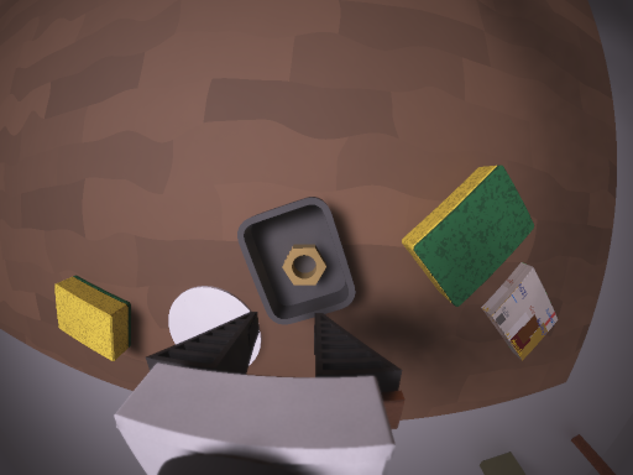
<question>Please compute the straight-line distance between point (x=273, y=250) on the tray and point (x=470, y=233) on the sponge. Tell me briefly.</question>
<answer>Roughly 17.1 cm.</answer>
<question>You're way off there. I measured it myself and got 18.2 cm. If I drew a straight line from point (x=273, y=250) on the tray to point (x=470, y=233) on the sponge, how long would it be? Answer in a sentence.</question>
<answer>You said it's 18.2 cm.</answer>
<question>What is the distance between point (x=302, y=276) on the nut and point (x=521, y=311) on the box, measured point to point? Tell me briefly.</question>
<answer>Straight line: 25.5 cm.</answer>
